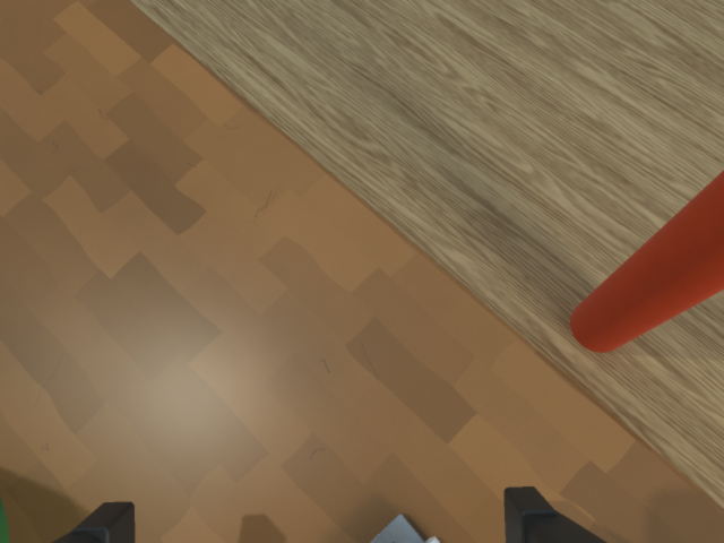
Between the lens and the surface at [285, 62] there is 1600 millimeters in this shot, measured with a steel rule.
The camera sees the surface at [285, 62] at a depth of 1600 millimeters.
